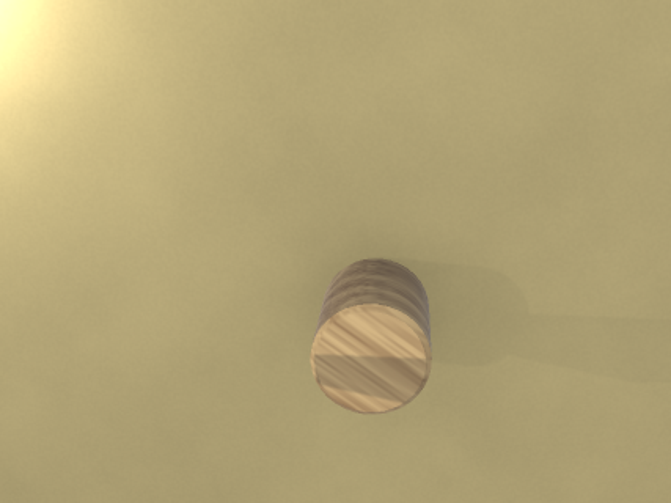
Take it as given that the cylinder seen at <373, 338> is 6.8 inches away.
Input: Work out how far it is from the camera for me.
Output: That's given as 6.8 inches.
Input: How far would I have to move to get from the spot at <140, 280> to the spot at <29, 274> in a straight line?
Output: It comes to 1 inch.
